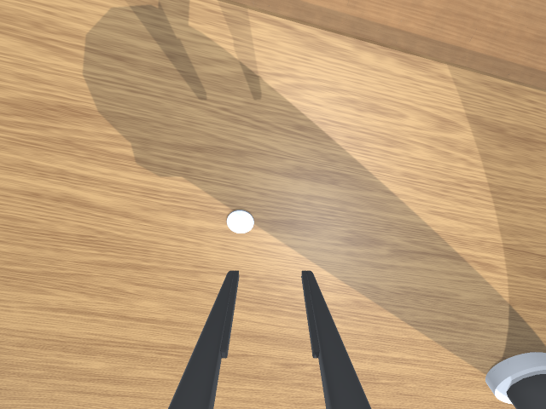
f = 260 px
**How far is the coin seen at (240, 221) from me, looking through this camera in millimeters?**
229 mm.

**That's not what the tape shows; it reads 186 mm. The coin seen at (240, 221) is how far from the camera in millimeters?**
186 mm.

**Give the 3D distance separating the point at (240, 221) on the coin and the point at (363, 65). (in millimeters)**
123 mm.

